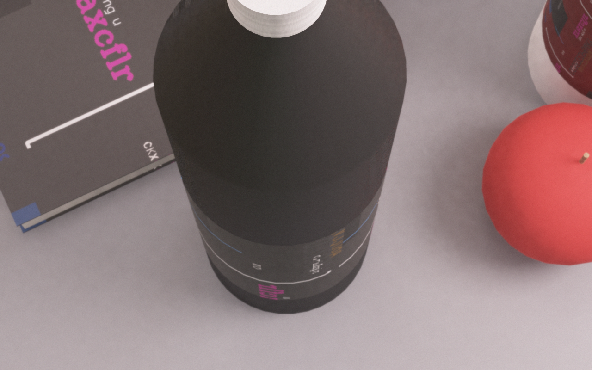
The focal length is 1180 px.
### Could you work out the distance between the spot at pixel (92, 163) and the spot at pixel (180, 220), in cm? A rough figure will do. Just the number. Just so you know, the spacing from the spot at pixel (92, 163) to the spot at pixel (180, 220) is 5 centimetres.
5

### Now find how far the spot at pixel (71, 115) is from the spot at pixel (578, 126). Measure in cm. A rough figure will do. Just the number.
24

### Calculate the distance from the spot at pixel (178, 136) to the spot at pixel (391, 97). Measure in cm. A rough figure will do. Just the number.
7

